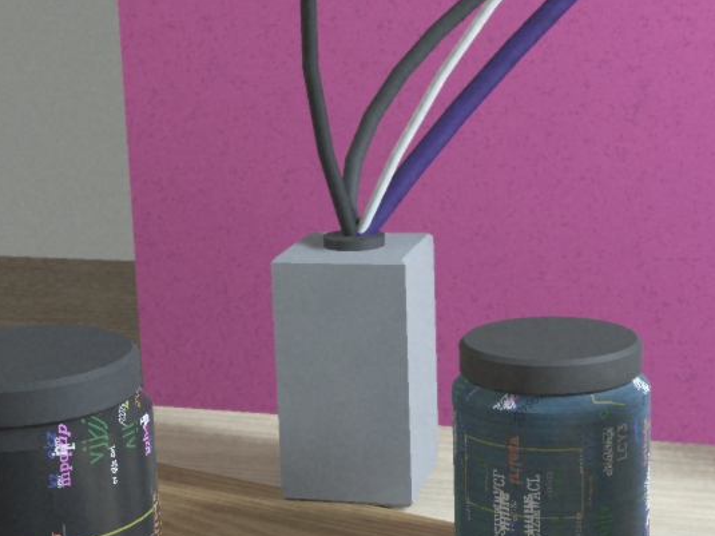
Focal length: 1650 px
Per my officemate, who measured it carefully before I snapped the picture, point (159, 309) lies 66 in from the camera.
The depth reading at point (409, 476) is 40.7 in.
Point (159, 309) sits 66 in from the camera.
